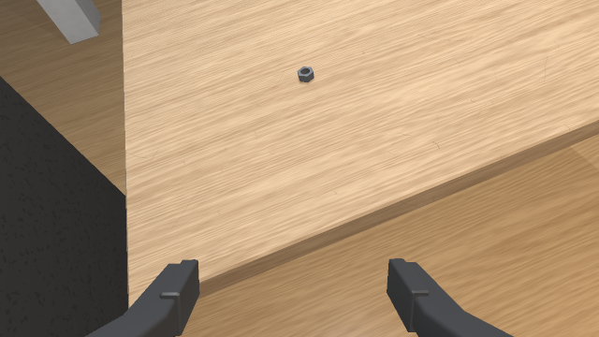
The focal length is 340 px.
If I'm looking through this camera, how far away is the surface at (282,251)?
25.8 centimeters

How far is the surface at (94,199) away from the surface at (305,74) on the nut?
73.9 centimeters

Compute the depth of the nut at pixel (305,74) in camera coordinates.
36.2 centimeters

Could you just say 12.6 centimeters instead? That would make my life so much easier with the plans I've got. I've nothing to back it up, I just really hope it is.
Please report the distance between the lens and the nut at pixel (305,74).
36.2 centimeters

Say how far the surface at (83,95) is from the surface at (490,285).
208.9 centimeters

